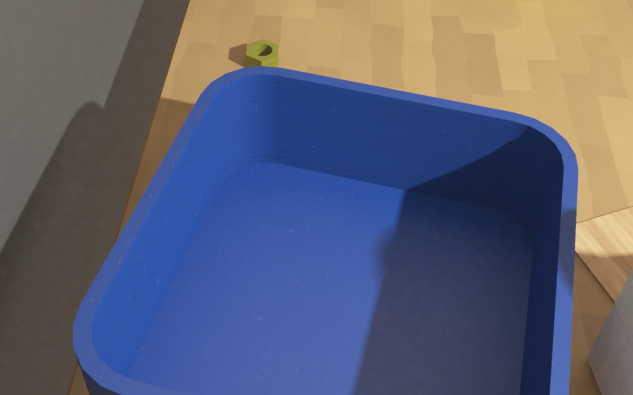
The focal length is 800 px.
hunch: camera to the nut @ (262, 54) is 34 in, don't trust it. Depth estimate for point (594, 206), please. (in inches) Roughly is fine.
16 in.
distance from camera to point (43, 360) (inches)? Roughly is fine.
17 in.
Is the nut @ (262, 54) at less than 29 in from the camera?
Yes.
